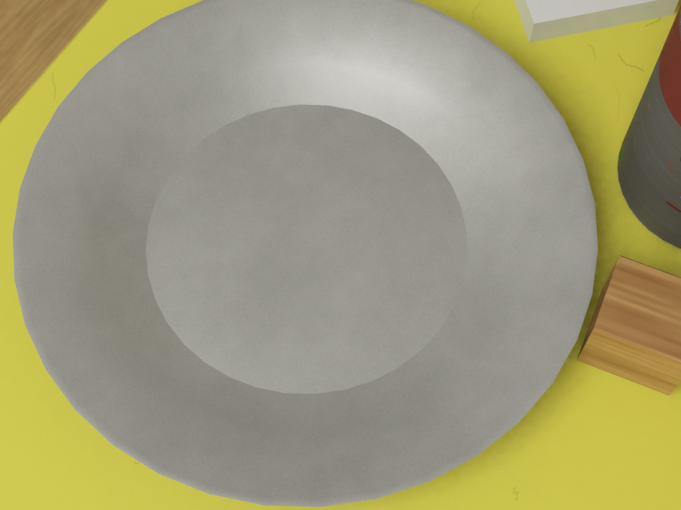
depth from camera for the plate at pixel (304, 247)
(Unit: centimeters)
48 centimeters
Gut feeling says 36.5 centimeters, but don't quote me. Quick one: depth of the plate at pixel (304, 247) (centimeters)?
48 centimeters
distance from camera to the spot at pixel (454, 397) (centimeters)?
44.3 centimeters
